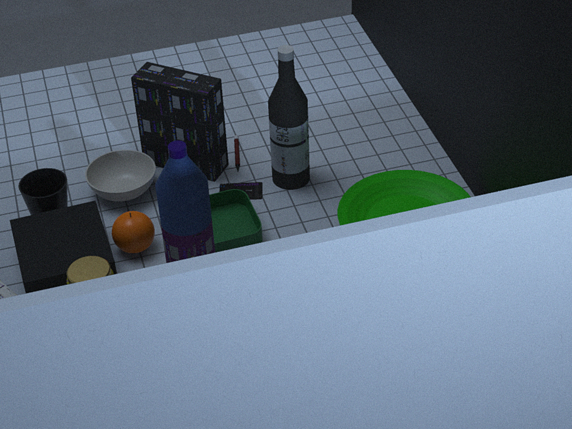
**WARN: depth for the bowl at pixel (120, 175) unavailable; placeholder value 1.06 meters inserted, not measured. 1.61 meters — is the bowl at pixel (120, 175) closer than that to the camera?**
No

